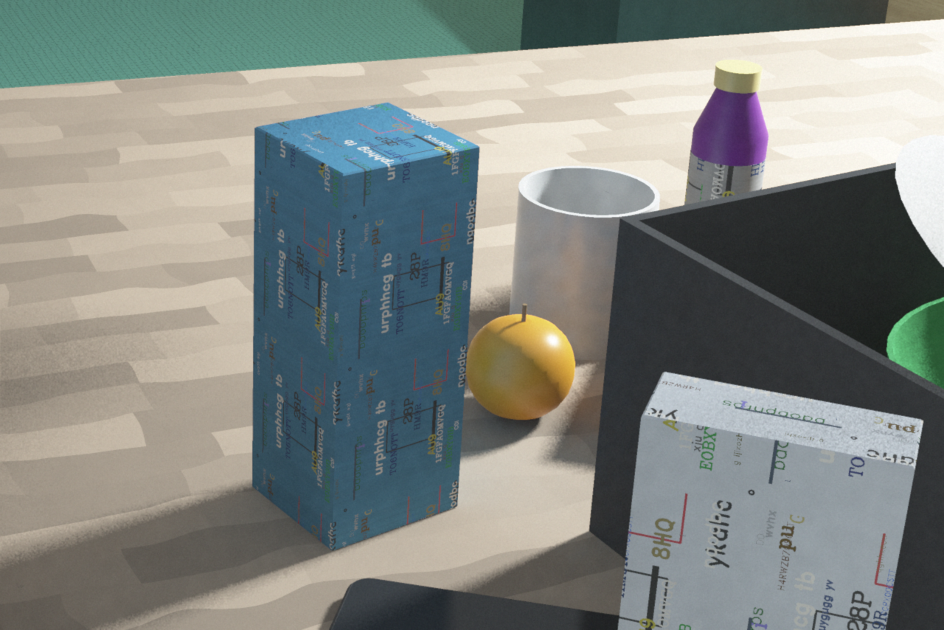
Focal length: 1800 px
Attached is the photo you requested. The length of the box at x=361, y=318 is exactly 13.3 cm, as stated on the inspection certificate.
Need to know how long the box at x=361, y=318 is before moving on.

13.3 cm

